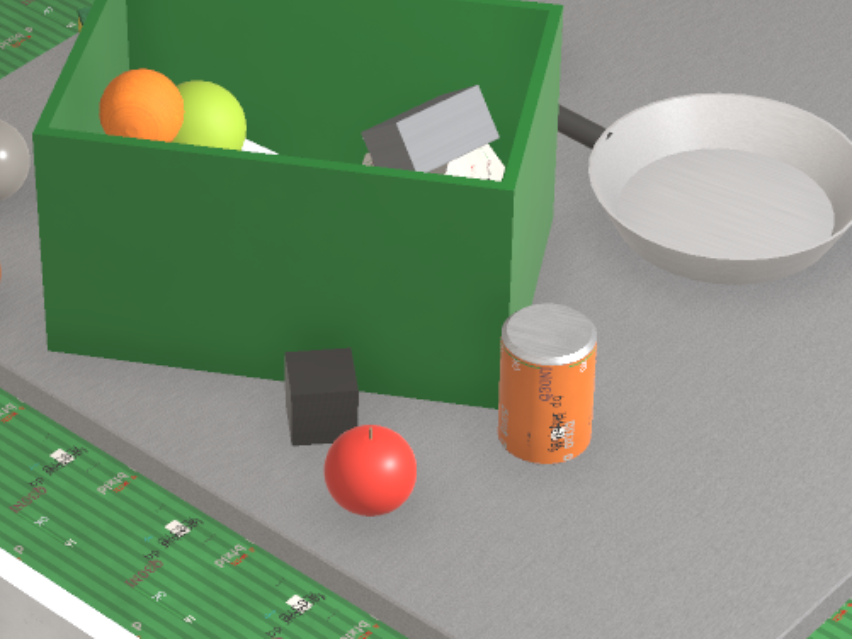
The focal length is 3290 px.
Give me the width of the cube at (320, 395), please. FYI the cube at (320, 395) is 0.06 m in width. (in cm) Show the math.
True span = 6.0 cm (from the question)
There's nothing to calculate: the width is 6.0 cm.
